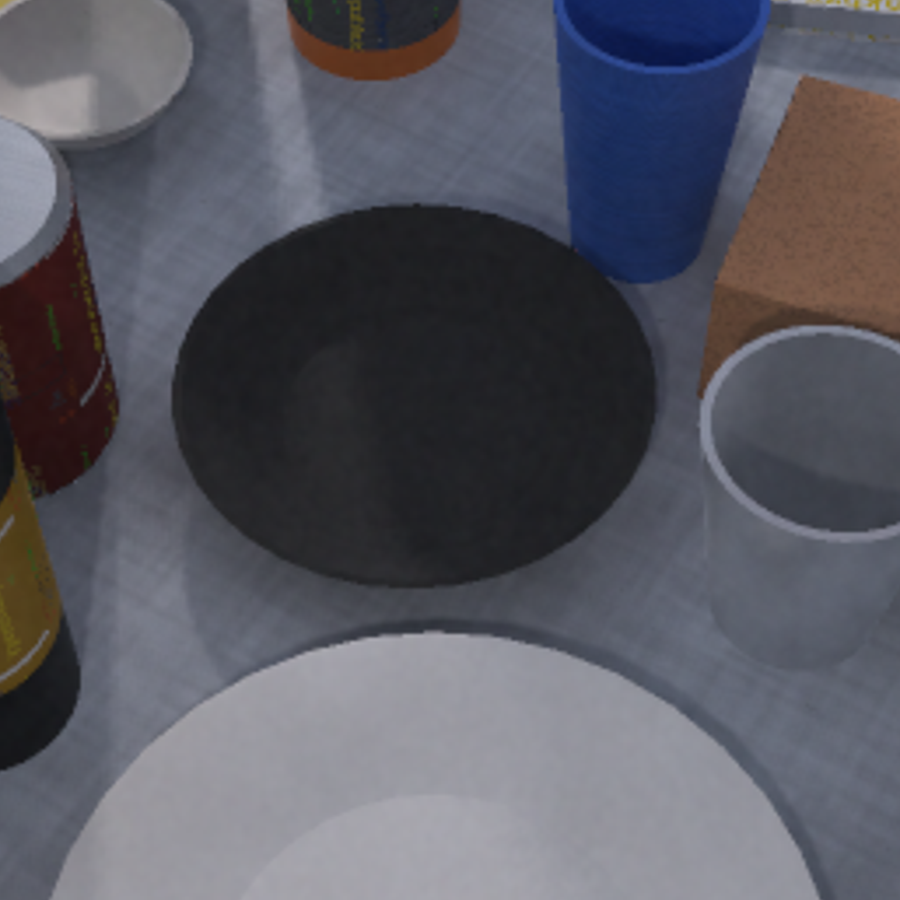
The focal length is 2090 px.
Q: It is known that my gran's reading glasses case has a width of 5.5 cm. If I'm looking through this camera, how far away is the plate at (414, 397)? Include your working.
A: Actual span ≈ 15.3 cm
Endpoints: (173, 395), (653, 395)
Span in the image = 653 − 173 = 480 px
Depth = focal length × actual span / span in the image = 2090 × 15.3 / 480 = 66.6 cm
